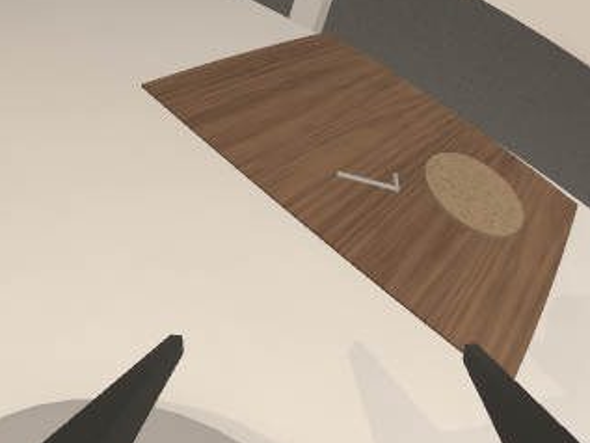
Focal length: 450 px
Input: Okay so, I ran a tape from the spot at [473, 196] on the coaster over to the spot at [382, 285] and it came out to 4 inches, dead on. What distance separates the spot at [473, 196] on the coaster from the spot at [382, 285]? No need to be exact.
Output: I get 4 inches.
